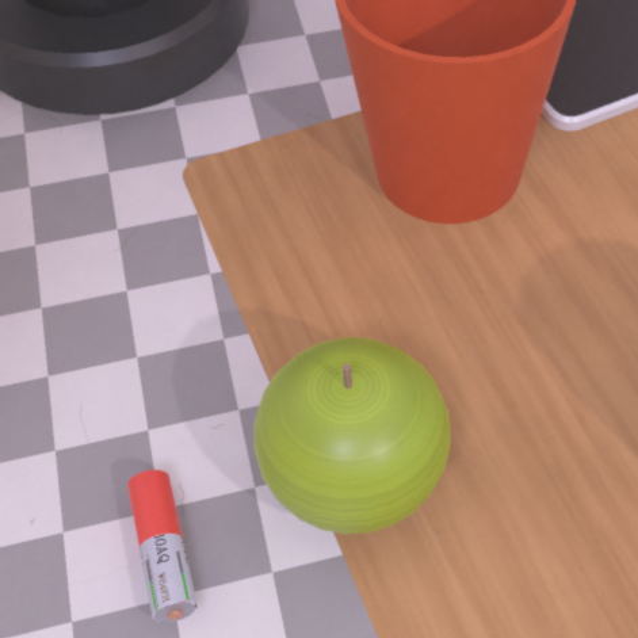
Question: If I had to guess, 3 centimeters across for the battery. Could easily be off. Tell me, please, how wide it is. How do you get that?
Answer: Depth ≈ 37.6 cm
Opposite edges: (139, 549), (182, 541)
Span in the image = √((182 - 139)² + (549 - 541)²) = 44 px
Focal length ≈ 1150 px
Physical span = depth · span in the image / focal length = 37.6 · 44 / 1150 = 1.4 cm
